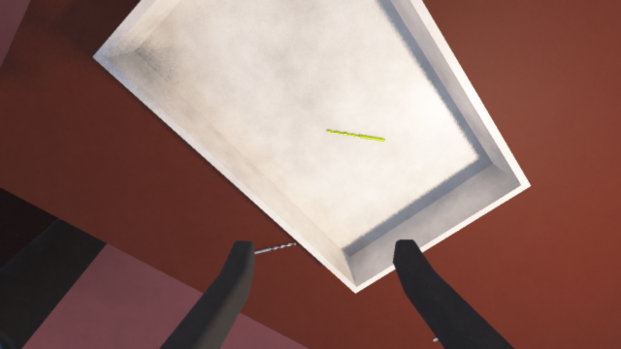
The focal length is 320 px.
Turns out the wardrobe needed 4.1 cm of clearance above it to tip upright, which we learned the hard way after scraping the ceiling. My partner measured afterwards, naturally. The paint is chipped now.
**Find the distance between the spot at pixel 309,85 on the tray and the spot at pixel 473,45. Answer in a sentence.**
I'd say 14.4 cm.

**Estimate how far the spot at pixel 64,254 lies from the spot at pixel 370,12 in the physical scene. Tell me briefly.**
54.6 cm

